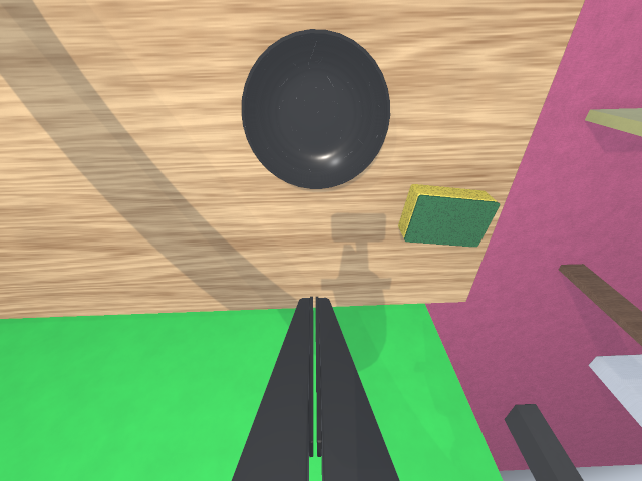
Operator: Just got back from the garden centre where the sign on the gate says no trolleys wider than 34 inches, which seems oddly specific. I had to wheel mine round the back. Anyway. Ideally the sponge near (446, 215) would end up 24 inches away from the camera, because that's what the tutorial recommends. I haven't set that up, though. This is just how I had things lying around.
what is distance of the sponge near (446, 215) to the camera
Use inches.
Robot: 15
